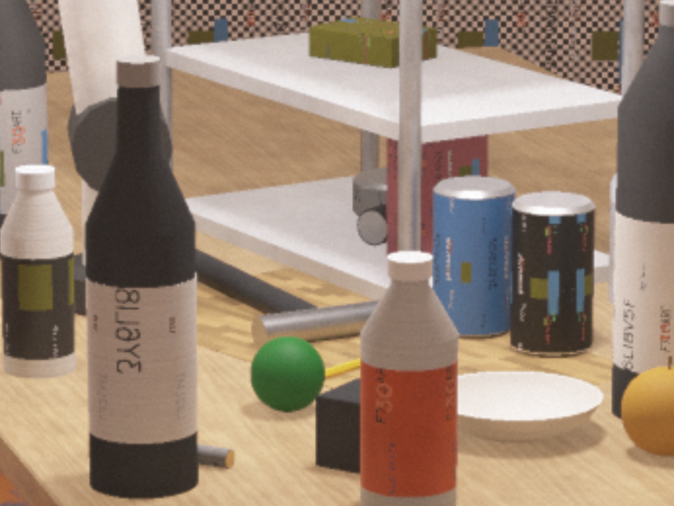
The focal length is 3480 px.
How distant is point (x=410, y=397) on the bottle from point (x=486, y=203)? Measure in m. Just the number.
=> 0.46
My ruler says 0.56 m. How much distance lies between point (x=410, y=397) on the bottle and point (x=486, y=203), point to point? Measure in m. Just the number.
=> 0.56
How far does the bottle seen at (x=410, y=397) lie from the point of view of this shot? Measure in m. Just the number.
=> 2.82
